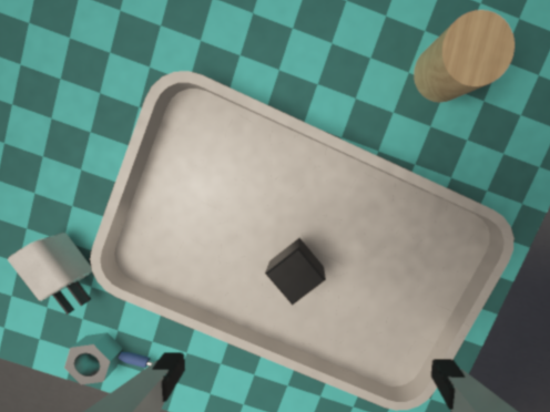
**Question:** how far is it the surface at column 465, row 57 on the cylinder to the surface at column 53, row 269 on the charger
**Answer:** I get 30.1 cm.

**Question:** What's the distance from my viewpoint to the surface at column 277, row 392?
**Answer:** About 25.5 cm from the camera.

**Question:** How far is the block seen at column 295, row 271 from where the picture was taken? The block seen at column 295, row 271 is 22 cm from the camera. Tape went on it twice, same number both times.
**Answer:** It's 22 cm, as stated.

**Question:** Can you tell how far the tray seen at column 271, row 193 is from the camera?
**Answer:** 24.7 cm.

